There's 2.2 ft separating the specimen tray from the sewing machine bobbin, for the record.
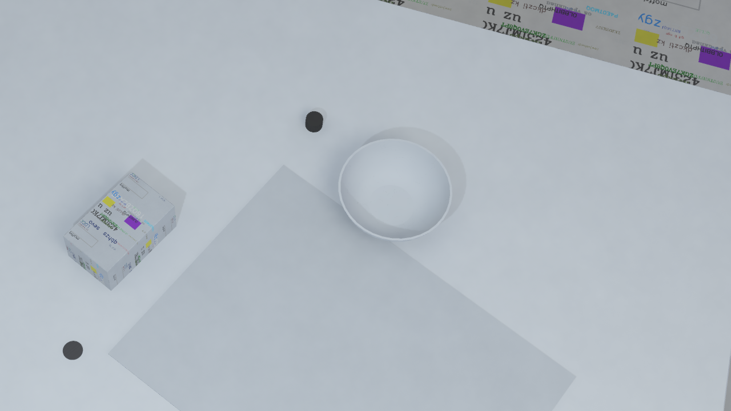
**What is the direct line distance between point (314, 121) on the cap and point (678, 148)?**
1.8 ft

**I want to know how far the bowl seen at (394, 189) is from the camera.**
5.8 ft

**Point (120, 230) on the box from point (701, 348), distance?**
2.6 ft

